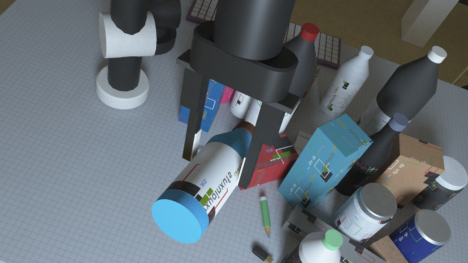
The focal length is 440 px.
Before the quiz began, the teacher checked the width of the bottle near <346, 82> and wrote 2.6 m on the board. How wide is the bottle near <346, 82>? 2.6 m can't be right. It looks like about 2.6 inches.
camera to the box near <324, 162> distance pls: 30.7 inches.
